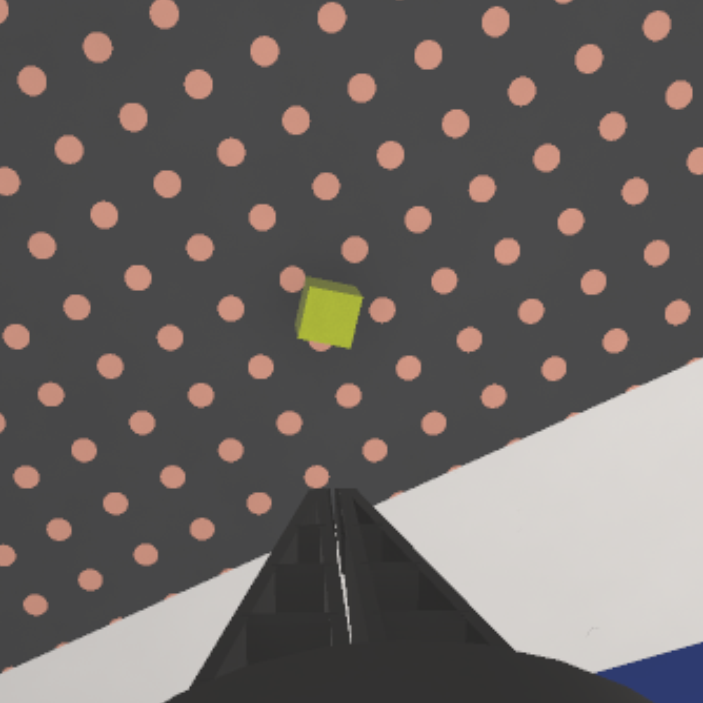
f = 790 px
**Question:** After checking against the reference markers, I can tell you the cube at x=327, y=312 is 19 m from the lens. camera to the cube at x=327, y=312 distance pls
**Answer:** I think there's been a mix-up: it looks like 0.355 m, not 19 m.

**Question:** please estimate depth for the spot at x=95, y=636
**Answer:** approximately 0.415 m

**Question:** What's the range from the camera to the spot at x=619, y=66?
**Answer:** approximately 0.366 m

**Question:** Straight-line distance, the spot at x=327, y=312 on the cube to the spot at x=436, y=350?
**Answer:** approximately 0.067 m

